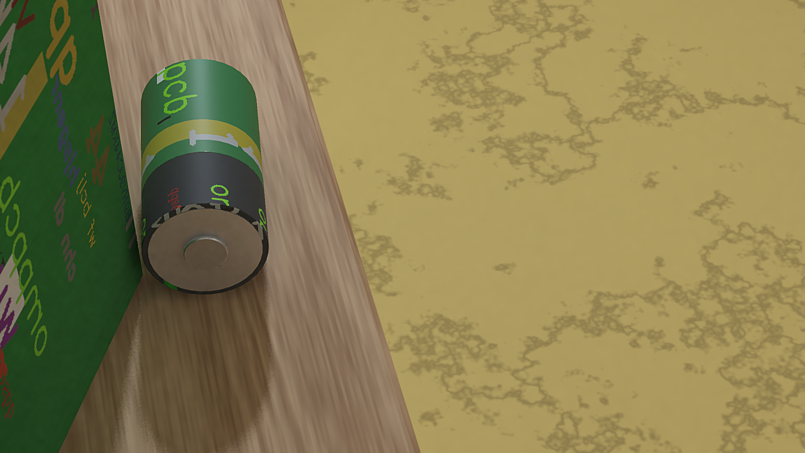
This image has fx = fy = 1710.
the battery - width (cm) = 3.2
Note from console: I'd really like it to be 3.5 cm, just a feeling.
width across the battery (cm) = 3.2
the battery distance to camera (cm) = 44
